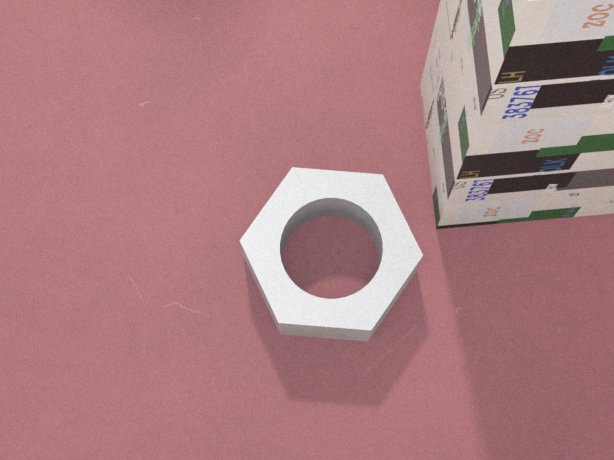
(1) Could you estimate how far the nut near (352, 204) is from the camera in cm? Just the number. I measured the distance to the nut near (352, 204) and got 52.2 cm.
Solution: 52.2
